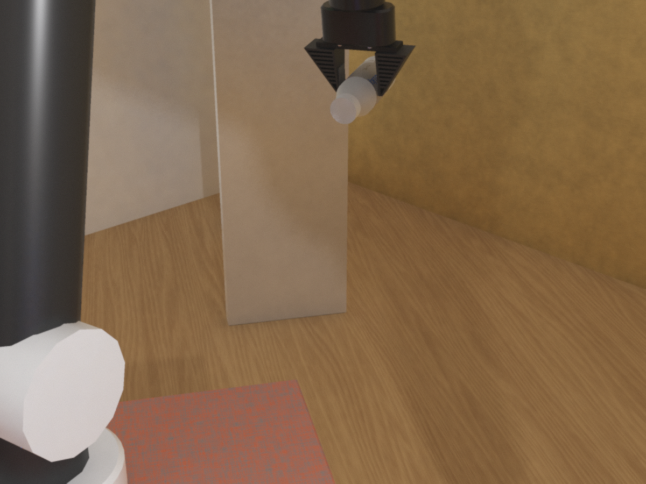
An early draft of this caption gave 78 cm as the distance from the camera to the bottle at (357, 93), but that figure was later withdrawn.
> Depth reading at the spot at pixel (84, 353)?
63.6 cm
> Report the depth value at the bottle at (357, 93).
96.9 cm
